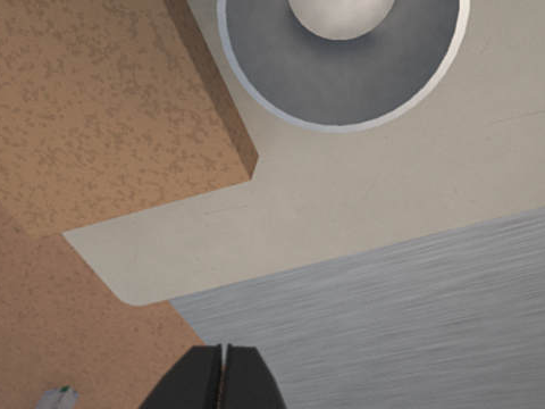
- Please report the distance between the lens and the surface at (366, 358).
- 37.4 cm
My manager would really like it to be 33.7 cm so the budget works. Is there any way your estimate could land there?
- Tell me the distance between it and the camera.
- 37.4 cm
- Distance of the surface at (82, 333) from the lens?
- 159.8 cm
